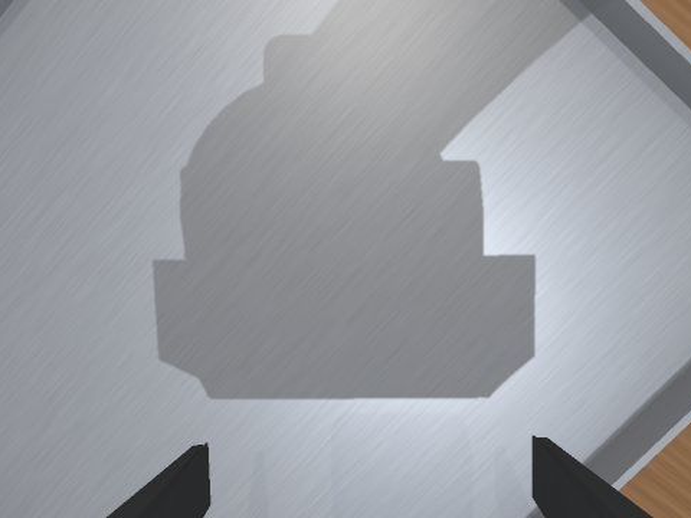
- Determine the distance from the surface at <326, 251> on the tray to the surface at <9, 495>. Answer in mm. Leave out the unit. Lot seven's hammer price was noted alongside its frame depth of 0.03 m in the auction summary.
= 147
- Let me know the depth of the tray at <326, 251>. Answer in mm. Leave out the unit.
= 156
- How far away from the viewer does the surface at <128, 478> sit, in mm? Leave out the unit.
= 169
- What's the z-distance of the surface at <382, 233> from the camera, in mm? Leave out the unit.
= 154
